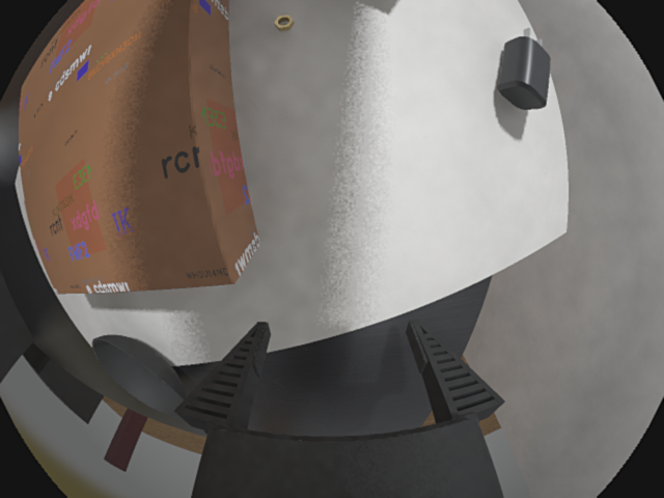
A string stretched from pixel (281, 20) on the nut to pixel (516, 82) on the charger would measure 14.2 cm.
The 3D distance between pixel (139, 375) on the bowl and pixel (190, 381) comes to 8.9 cm.
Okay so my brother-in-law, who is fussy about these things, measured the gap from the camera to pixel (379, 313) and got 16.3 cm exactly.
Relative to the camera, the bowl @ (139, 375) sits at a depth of 19.3 cm.
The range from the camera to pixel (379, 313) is 16.3 cm.
